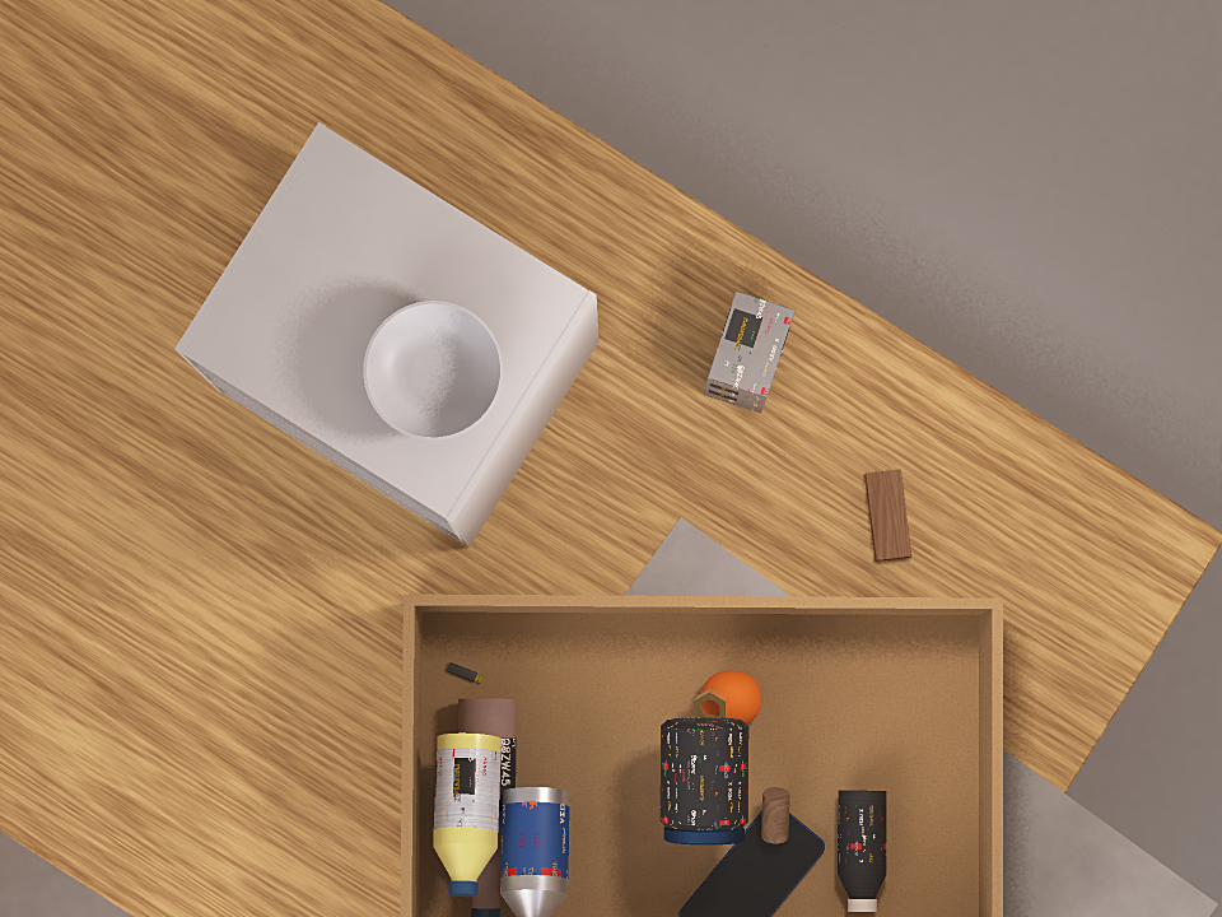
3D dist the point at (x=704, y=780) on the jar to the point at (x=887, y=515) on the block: 36 cm
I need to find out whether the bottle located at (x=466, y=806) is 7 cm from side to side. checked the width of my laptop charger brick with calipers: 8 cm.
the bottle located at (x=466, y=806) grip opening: 6 cm
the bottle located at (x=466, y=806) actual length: 16 cm
